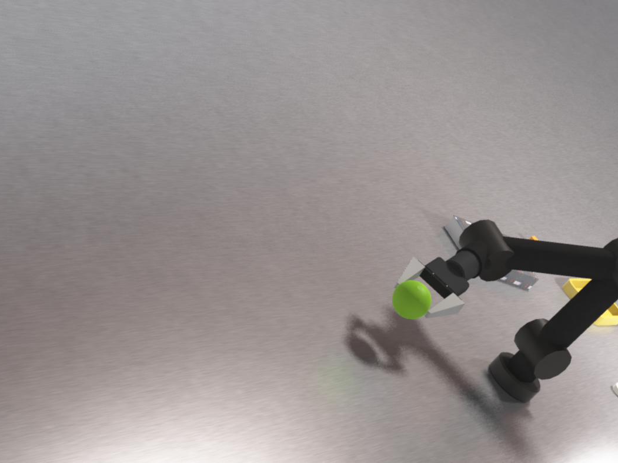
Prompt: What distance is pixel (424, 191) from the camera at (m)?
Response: 4.21

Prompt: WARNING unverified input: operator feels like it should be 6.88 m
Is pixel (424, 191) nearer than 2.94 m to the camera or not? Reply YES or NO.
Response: NO.

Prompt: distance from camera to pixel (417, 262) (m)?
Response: 3.5

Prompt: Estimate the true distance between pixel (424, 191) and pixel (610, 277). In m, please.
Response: 0.71

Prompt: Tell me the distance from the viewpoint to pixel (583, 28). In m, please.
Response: 6.38

